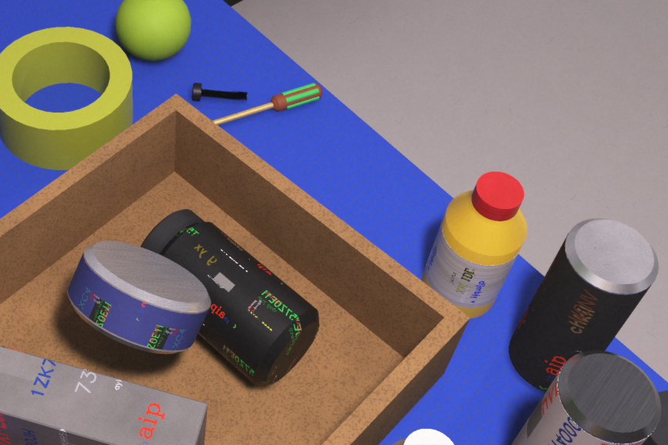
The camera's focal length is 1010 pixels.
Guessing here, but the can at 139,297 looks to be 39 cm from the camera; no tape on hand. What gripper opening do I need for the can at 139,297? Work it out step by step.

Depth ≈ 60.5 cm
Endpoints: (76, 271), (202, 325)
Size in the image = √((202 − 76)² + (325 − 271)²) = 137 px
Actual size = depth × size in the image ÷ focal length = 60.5 × 137 ÷ 1010 = 8.2 cm
